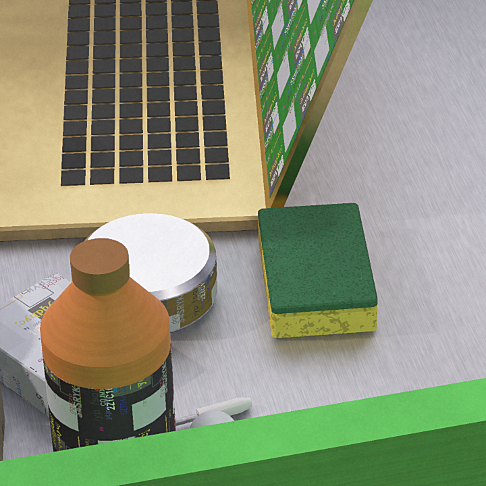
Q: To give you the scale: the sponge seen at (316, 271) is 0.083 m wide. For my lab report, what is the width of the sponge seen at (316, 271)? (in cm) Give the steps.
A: Real size = 8.3 cm (as stated)
There's nothing to calculate: the width is 8.3 cm.
